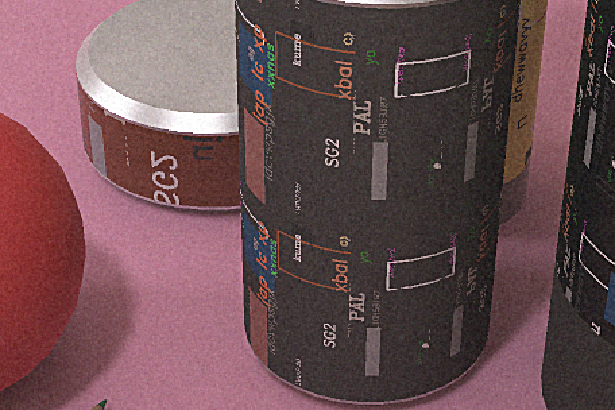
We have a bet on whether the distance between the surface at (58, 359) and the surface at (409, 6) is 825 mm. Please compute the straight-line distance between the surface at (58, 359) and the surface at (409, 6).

148 mm.

